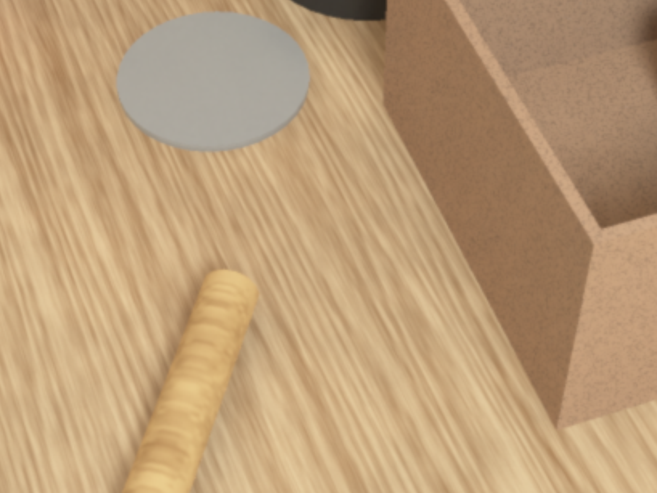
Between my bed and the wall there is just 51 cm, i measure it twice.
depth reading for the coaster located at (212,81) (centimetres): 76.7
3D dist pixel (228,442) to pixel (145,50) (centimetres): 23.5
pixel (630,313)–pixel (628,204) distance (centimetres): 13.3
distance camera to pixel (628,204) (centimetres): 71.7
